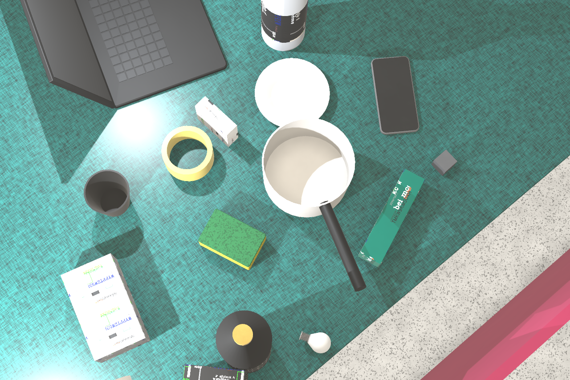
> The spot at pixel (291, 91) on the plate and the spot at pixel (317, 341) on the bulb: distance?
0.49 m
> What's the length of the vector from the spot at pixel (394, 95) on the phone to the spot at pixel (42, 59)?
0.67 m
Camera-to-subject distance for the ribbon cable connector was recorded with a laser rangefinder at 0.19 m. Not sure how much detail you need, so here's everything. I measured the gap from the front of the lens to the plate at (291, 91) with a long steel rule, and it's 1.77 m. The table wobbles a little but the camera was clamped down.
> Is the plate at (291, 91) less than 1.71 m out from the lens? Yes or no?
no
